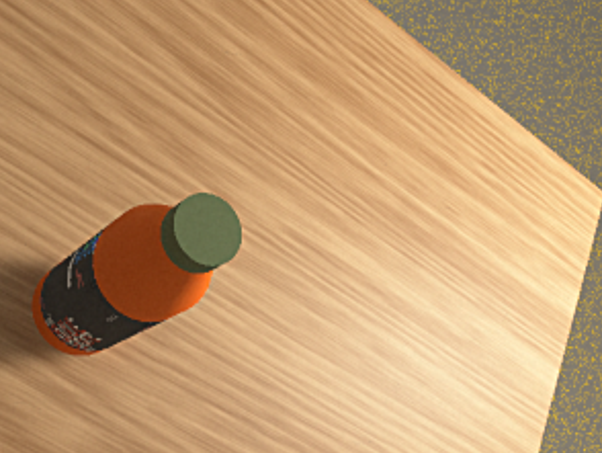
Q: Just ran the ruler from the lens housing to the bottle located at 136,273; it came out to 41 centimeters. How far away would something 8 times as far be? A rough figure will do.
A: 328 centimeters.
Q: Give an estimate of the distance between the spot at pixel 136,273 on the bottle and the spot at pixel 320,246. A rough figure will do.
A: 23 centimeters.
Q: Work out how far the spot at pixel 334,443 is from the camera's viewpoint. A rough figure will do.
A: 59 centimeters.
